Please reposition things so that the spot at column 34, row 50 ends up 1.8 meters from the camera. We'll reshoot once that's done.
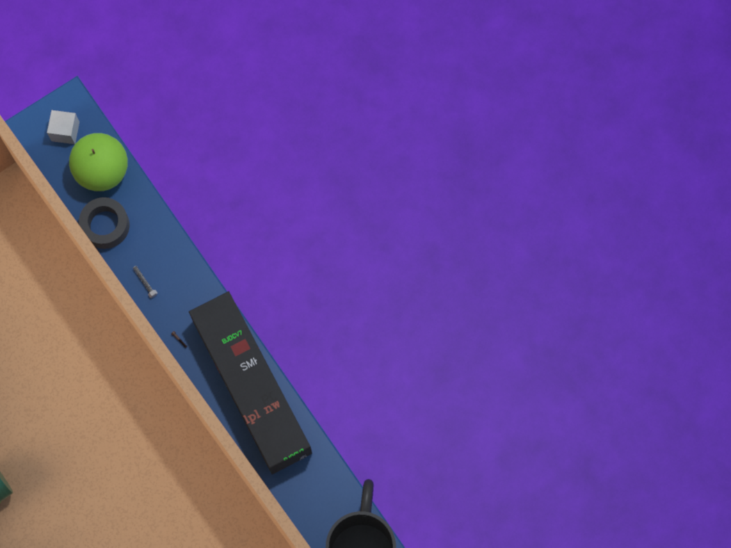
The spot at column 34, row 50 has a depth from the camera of 2.8 meters.
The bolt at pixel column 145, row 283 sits 1.8 meters from the camera.
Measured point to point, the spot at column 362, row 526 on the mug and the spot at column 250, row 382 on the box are 0.2 meters apart.
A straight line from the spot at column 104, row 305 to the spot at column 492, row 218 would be 1 meter long.
